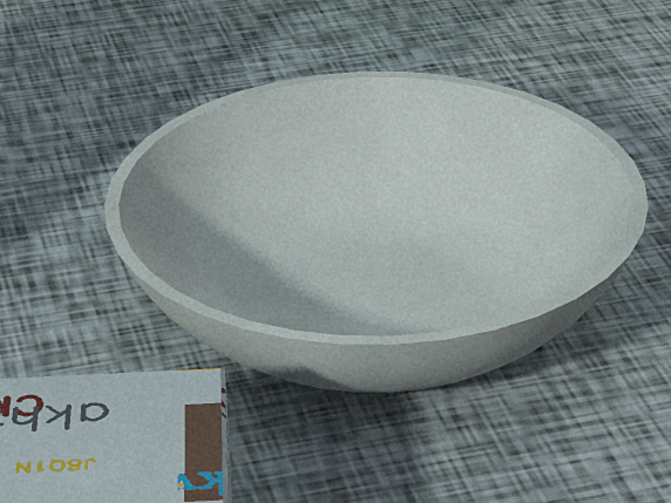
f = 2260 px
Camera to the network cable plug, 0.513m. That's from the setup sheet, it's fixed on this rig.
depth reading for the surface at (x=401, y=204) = 0.526m
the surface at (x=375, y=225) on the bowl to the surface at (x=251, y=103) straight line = 0.04m
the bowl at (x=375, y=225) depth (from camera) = 0.524m
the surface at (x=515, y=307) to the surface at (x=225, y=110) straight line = 0.083m
